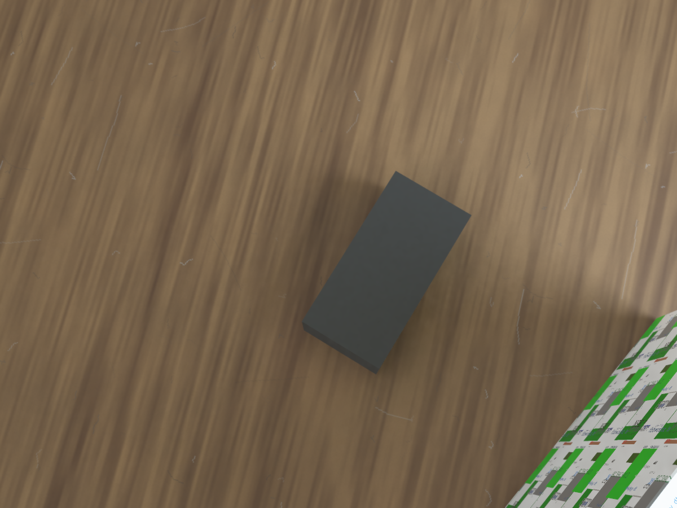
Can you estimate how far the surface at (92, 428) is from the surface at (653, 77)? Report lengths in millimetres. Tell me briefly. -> It comes to 395 mm.
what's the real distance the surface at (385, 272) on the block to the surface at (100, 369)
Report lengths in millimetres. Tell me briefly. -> Somewhere around 174 mm.
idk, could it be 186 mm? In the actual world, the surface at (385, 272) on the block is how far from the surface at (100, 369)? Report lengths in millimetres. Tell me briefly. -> Close to 174 mm.
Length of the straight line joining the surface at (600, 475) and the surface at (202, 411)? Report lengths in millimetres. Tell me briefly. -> I get 232 mm.
